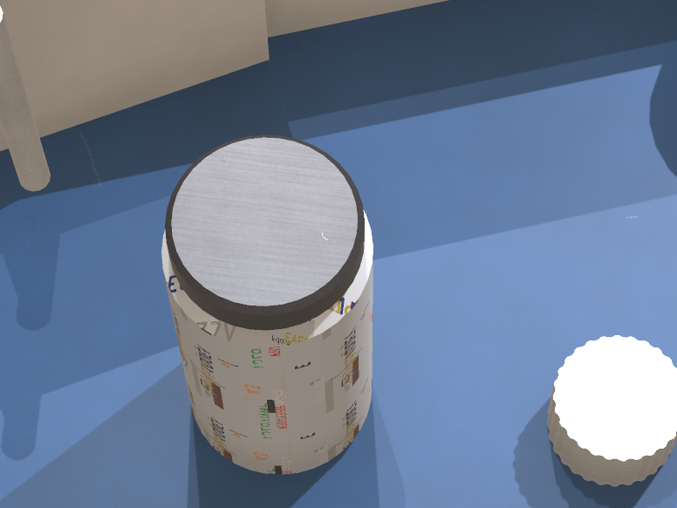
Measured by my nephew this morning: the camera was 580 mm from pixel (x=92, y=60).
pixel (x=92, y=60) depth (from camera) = 580 mm
